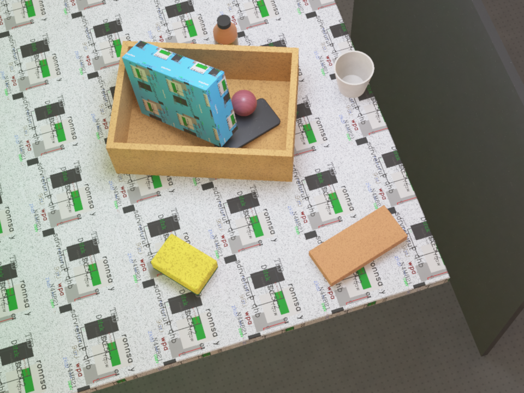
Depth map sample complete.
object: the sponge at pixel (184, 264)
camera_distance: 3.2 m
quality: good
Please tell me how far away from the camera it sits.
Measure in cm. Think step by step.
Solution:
Distance from the camera: about 320.0 cm, as given
There's nothing to calculate: the depth is 320.0 cm.
